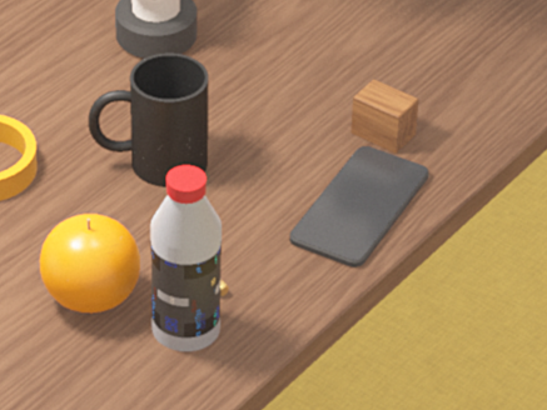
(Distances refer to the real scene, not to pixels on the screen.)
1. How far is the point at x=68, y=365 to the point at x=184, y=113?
0.25 m
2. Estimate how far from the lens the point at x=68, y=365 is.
1.82 m
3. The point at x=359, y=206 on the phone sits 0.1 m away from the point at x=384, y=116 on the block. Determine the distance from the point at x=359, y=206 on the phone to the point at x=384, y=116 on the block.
0.1 m
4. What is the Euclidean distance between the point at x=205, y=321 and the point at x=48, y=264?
0.14 m
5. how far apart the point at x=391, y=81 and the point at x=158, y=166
0.27 m
